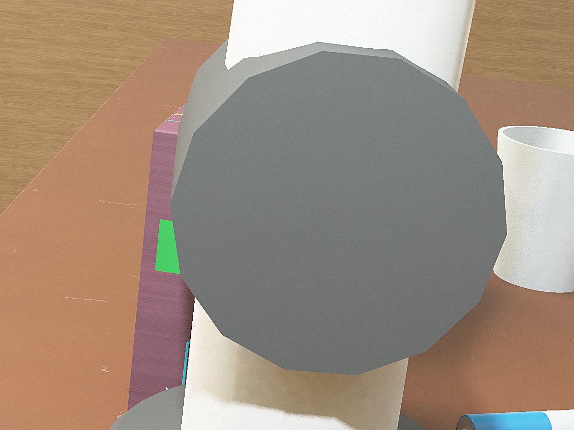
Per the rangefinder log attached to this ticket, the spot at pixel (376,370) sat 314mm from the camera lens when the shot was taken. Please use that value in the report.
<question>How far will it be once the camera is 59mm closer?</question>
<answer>255mm</answer>
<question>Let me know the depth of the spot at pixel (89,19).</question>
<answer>roughly 2633mm</answer>
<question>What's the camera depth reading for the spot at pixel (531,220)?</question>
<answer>roughly 594mm</answer>
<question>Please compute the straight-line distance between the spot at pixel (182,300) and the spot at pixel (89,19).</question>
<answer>roughly 2310mm</answer>
